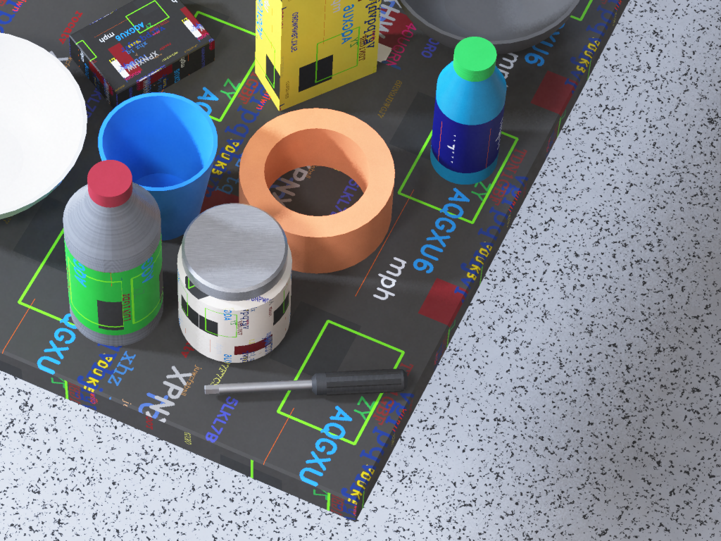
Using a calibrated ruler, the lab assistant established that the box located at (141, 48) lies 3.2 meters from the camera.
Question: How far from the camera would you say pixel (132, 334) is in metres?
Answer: 3.05 meters.

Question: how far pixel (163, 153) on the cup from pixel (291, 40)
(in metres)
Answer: 0.17 meters.

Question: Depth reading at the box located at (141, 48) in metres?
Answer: 3.2 meters.

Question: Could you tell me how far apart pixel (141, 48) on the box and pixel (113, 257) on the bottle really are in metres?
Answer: 0.34 meters.

